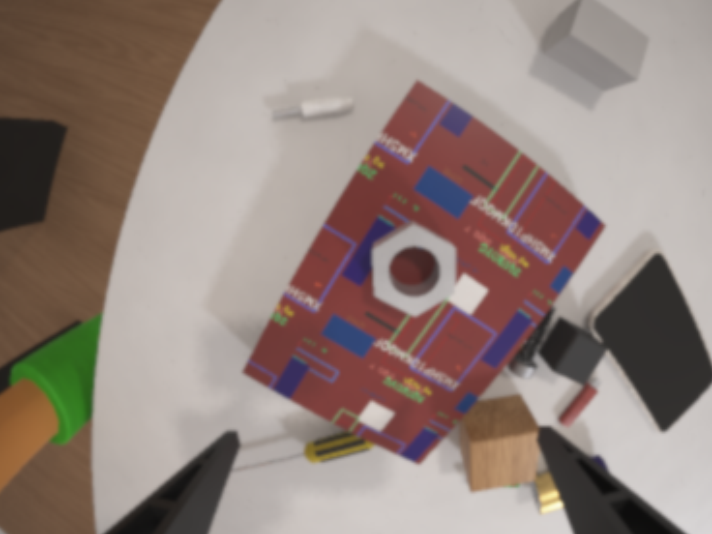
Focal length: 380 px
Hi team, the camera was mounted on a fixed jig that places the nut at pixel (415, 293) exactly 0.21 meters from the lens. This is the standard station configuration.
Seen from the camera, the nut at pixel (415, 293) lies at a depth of 0.21 meters.
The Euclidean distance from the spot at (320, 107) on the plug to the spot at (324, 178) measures 0.05 meters.
